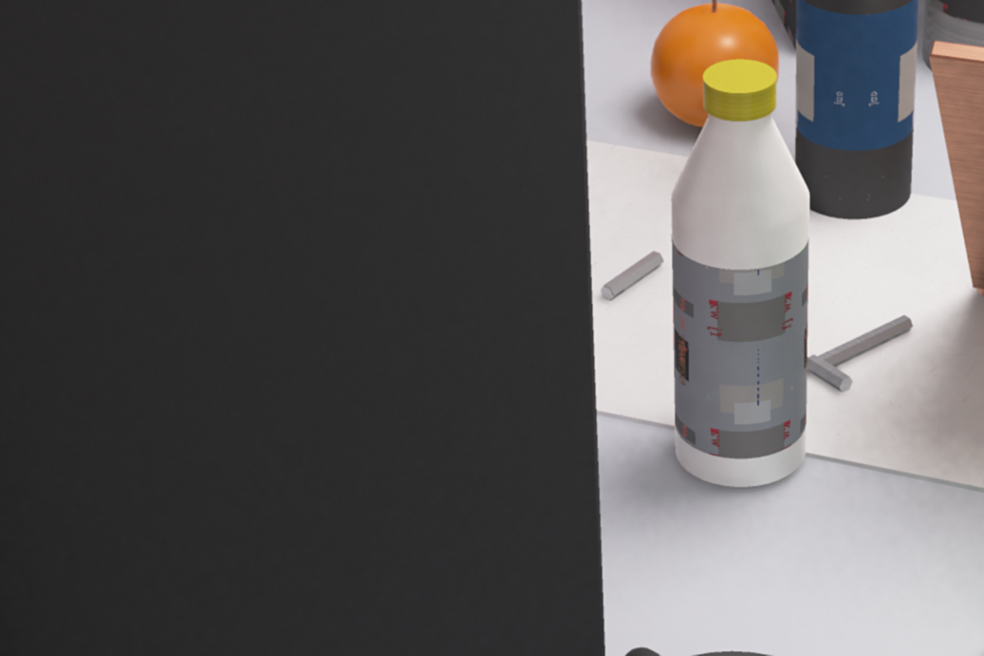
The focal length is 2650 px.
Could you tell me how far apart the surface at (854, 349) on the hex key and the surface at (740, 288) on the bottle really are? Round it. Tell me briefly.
It's about 0.15 meters.

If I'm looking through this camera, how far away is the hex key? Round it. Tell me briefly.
It's 1.23 meters away.

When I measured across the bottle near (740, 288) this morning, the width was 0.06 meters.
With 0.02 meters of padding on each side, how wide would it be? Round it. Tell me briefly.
Going by the figure you gave, it's 0.1 meters.

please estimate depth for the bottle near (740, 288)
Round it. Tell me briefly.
1.16 meters.

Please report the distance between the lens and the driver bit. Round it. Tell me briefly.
1.37 meters.

